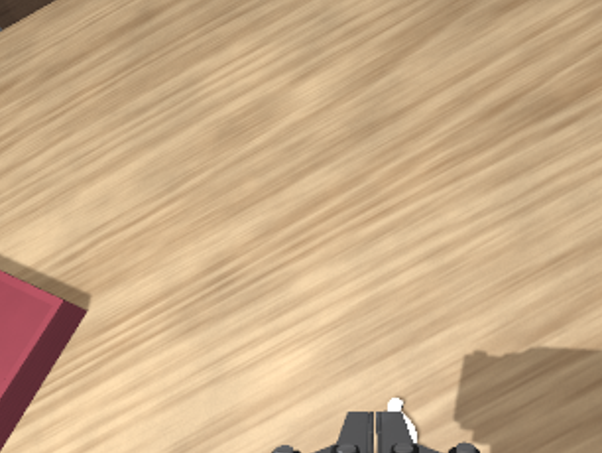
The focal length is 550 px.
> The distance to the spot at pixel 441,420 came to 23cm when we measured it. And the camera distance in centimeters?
23 cm
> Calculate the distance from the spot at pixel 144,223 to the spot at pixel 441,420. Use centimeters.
~21.1 cm
